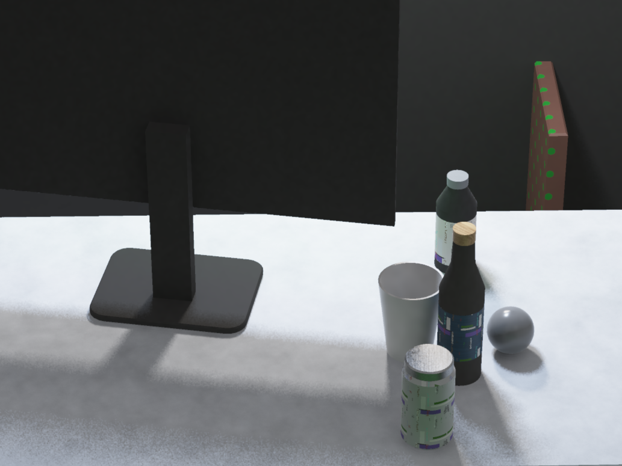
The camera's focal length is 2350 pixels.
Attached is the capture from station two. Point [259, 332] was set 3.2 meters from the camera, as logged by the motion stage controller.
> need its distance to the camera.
From what you told me, 3.2 meters.
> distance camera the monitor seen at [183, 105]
The depth is 3.1 meters.
